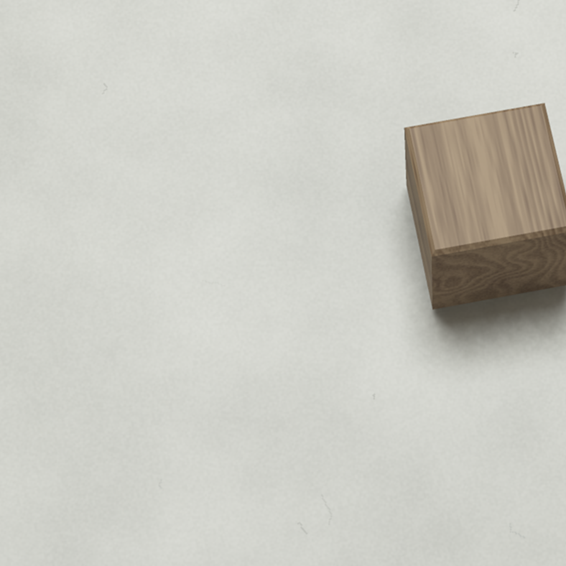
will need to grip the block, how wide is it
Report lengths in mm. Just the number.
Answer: 32
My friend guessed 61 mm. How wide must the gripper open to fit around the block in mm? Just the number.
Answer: 32
